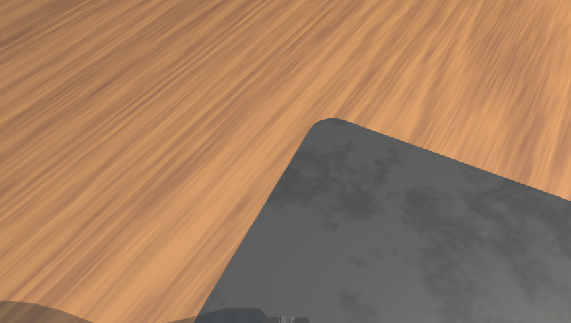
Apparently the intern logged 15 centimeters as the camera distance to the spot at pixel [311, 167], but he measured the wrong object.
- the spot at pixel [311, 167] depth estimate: 17 centimeters.
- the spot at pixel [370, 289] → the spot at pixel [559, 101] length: 14 centimeters.
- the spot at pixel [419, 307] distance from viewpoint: 13 centimeters.
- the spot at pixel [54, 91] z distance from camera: 20 centimeters.
